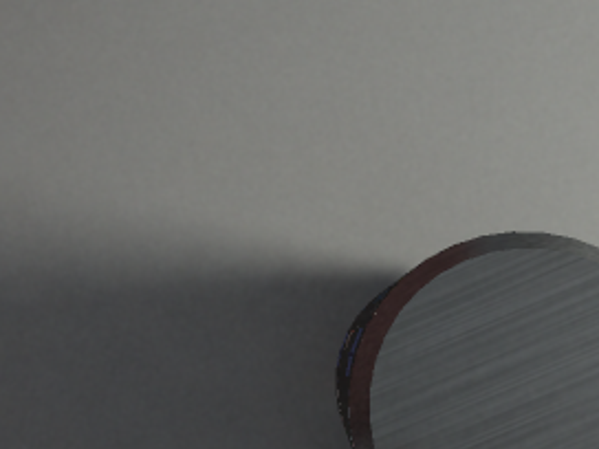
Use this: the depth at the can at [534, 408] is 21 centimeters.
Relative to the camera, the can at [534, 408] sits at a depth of 21 centimeters.
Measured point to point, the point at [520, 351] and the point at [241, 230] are 17 centimeters apart.
